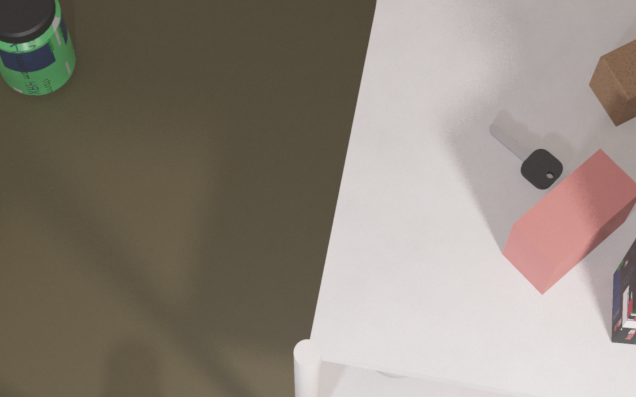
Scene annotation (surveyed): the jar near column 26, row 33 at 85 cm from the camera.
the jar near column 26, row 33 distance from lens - 85 cm
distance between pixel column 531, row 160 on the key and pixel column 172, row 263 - 30.4 cm
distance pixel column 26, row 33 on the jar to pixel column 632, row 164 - 36.9 cm
